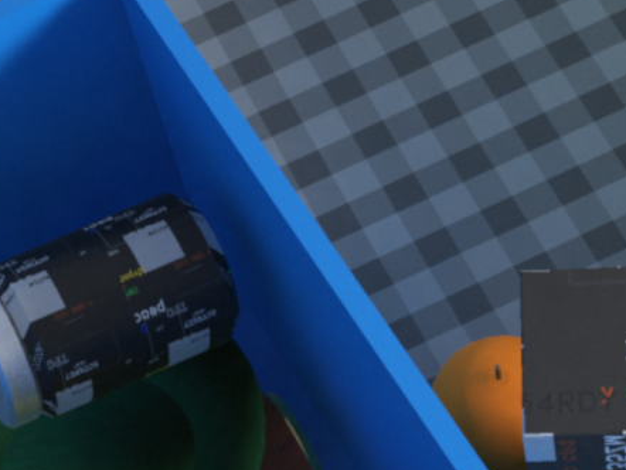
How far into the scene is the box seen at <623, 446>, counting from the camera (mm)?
940 mm

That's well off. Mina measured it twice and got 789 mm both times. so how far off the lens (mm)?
789 mm

